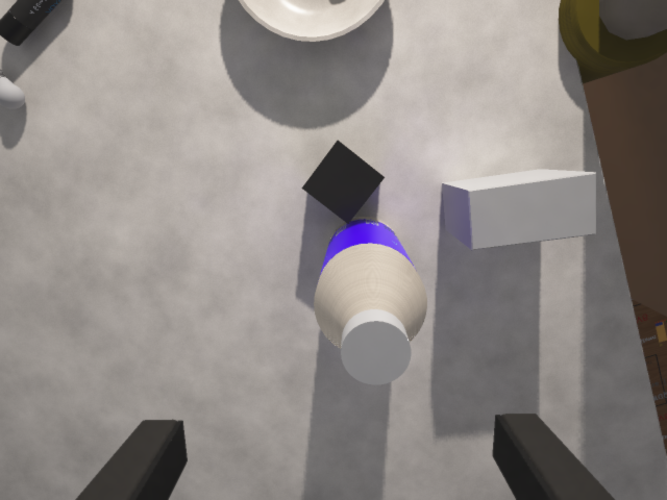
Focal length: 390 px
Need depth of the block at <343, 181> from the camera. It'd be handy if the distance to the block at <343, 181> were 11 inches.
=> 11.5 inches or so.
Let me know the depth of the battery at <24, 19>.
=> Roughly 12 inches.
